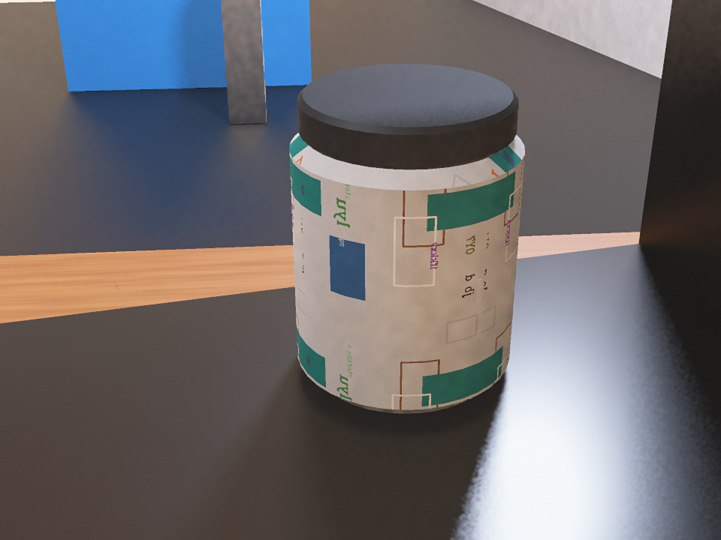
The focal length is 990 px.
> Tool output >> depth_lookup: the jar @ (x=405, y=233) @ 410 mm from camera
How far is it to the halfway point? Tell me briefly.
It works out to 205 mm.
